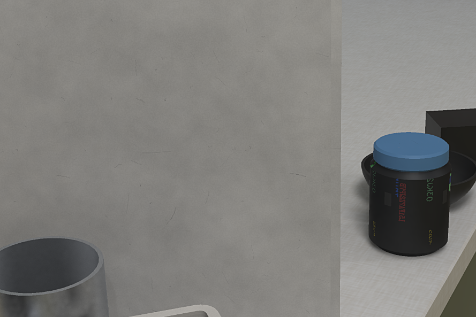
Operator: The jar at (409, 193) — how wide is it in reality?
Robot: 0.066 meters
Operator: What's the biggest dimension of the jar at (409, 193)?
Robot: 0.109 meters
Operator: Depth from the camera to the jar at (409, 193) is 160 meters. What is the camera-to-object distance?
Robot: 160 meters can't be right. It looks like about 0.748 meters.
